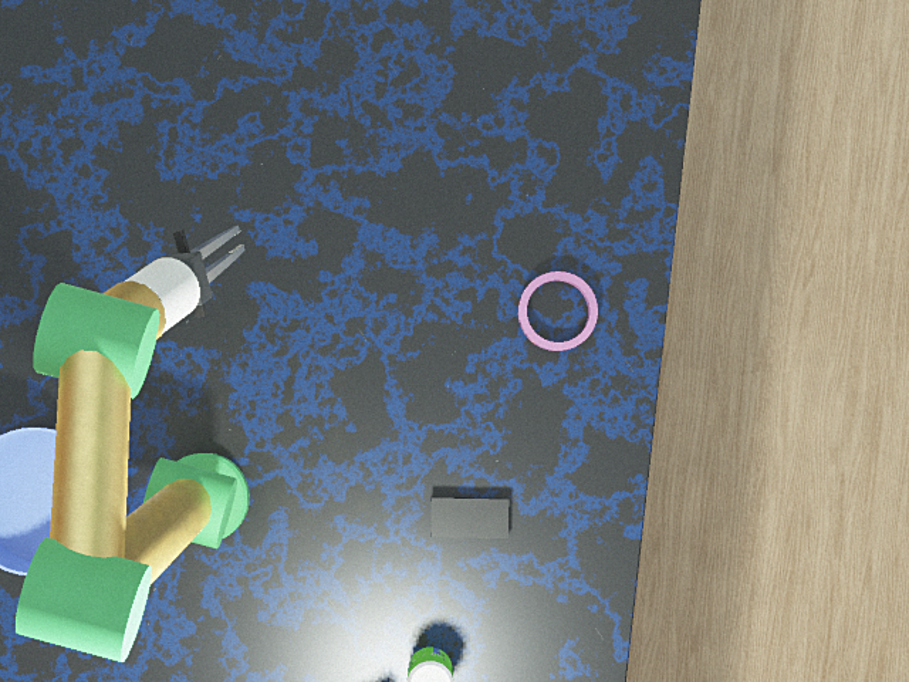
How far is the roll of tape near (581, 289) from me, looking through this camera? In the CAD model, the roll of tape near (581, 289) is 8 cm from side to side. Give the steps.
Actual size = 8.0 cm (from the question)
Edges: (519, 311), (597, 311)
Size in the image = 597 - 519 = 78 px
Focal length ≈ 1810 px
Distance from the camera = focal length · actual size / size in the image = 1810 · 8.0 / 78 = 185.6 cm
